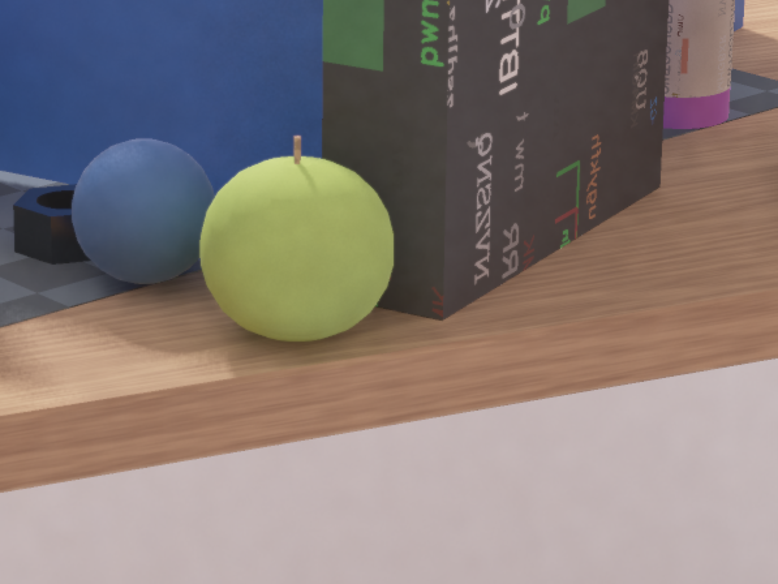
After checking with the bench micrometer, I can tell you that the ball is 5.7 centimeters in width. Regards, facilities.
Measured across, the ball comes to 5.7 centimeters.
